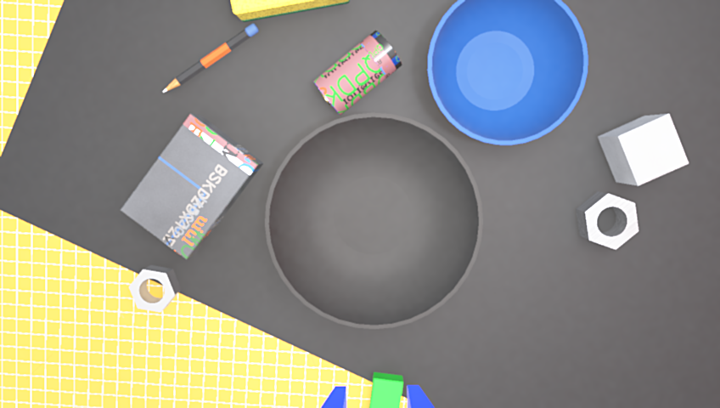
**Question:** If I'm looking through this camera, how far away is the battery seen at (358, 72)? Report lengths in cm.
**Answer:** about 41.9 centimeters

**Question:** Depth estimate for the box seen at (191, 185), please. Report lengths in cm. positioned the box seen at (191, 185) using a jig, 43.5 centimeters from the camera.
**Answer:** 43.5 centimeters

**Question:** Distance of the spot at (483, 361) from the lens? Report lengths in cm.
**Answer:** about 47.7 centimeters

